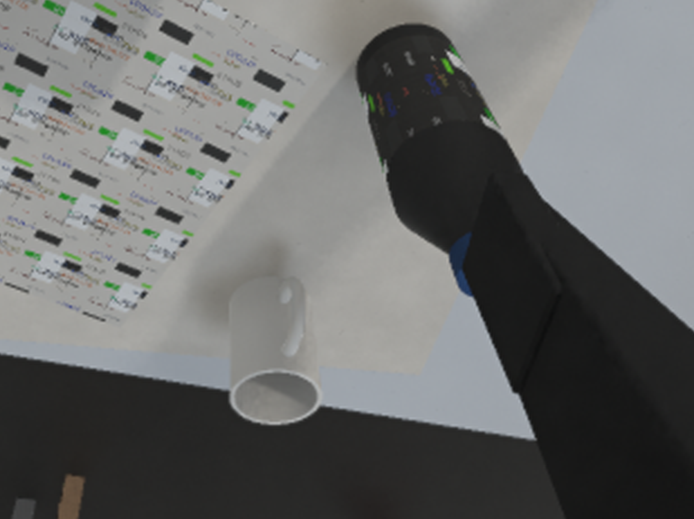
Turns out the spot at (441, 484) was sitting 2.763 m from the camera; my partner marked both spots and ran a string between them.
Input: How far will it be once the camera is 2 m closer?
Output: 0.763 m
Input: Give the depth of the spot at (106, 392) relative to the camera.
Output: approx. 2.182 m
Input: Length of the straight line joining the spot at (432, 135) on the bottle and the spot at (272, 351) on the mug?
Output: approx. 0.23 m
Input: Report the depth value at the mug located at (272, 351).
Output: approx. 0.508 m
